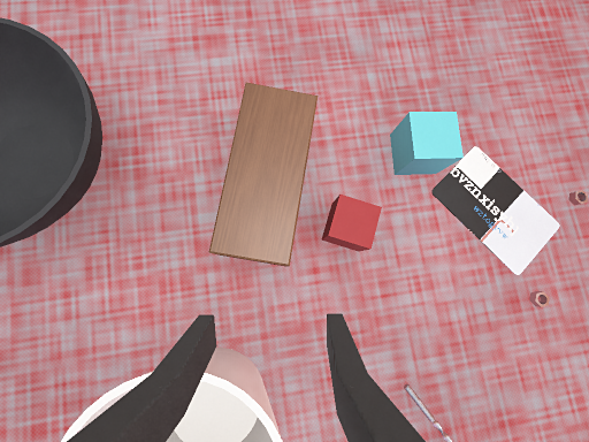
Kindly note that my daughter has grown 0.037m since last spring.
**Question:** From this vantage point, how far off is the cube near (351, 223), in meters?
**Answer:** 0.177

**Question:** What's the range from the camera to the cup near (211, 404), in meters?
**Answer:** 0.177

